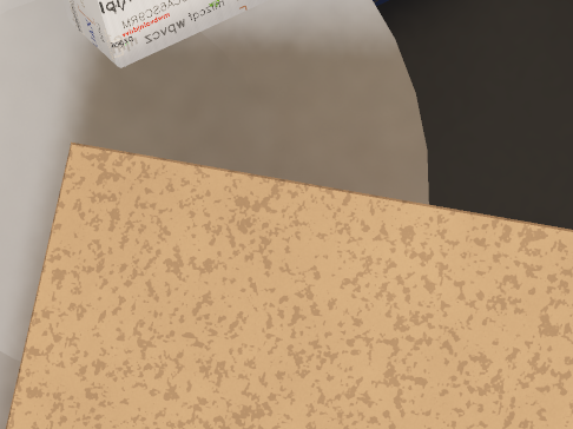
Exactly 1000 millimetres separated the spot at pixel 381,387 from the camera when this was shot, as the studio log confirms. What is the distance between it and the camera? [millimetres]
From what you told me, 1000 millimetres.
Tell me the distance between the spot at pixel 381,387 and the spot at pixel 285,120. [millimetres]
148 millimetres
